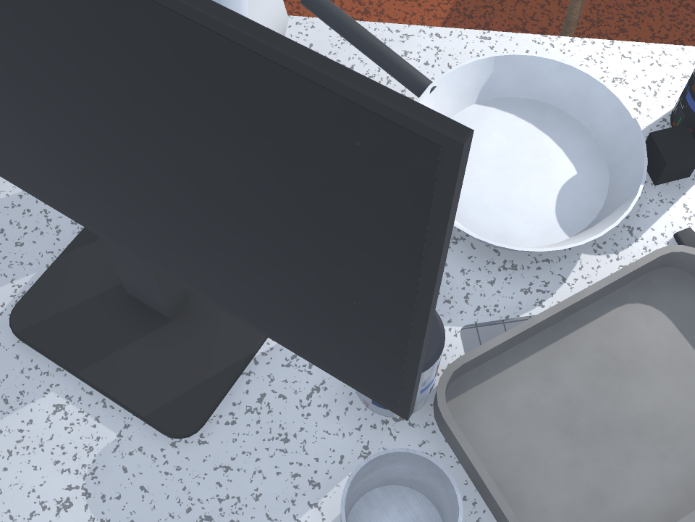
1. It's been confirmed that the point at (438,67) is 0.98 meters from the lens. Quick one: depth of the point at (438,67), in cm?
The distance between the lens and the point at (438,67) is 98 cm.
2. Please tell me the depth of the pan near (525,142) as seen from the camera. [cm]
Seen from the camera, the pan near (525,142) lies at a depth of 92.8 cm.
